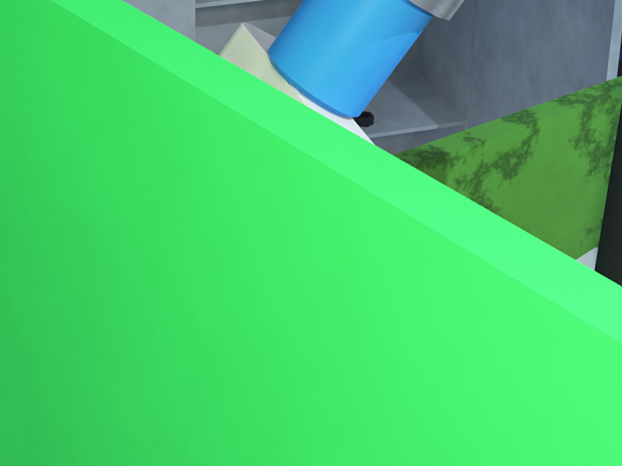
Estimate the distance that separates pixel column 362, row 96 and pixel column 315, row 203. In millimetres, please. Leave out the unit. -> 322
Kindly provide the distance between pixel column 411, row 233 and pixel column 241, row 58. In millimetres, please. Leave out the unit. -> 395
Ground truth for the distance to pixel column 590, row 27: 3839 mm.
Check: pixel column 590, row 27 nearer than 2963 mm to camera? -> No.
